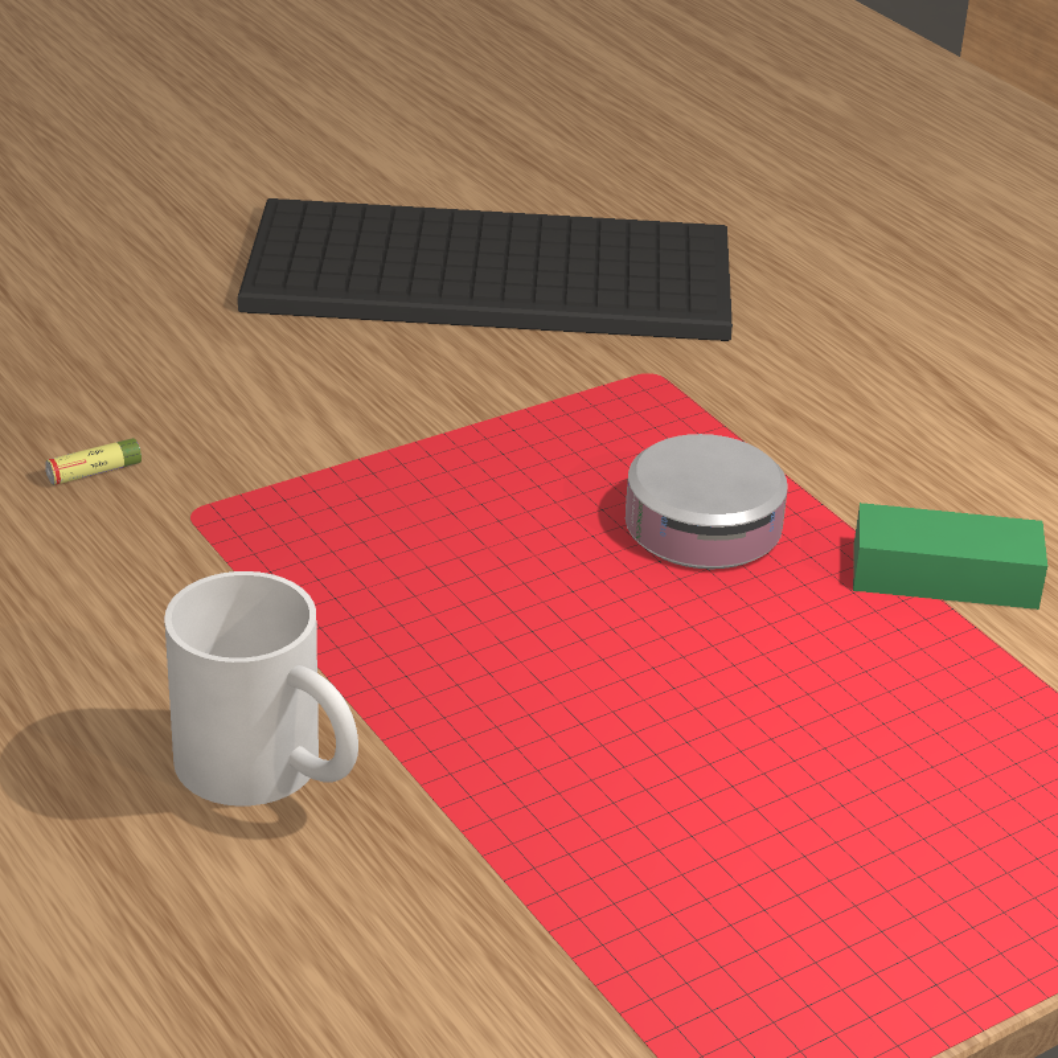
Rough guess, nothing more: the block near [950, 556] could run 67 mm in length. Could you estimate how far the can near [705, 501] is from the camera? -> Depth: 1212 mm.
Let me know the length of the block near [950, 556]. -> That's around 99 mm.
